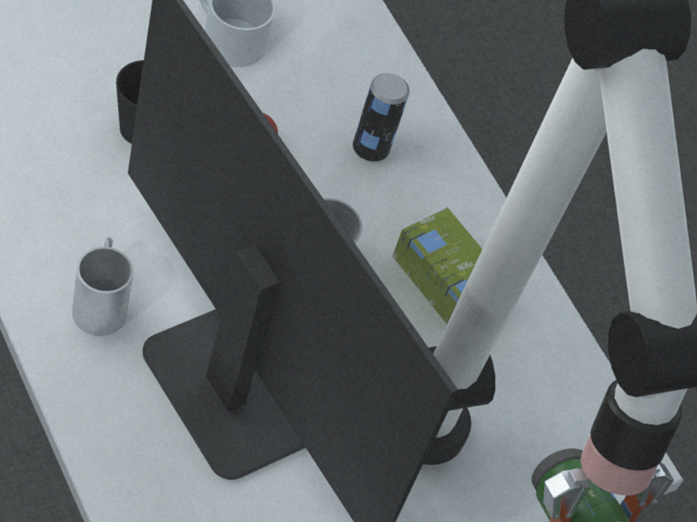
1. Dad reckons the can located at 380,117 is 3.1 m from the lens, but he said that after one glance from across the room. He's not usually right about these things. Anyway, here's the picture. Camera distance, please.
I'd estimate 2.33 m.
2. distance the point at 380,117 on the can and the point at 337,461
About 0.55 m.
